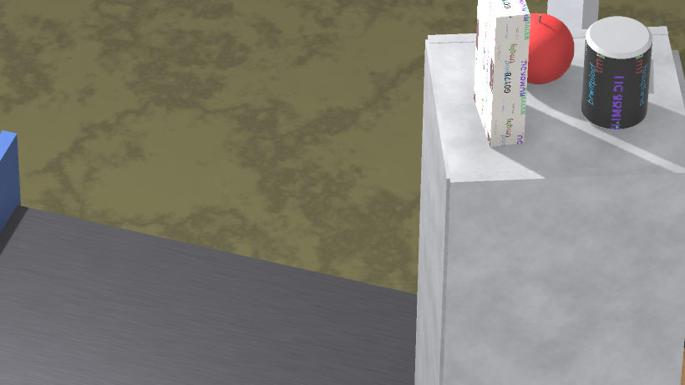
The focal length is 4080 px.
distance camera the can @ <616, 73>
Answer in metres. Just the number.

4.5

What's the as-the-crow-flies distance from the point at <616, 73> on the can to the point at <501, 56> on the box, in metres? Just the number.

0.14

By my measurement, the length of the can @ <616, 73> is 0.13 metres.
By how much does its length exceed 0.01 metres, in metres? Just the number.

0.12

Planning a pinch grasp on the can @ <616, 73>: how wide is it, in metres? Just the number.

0.08

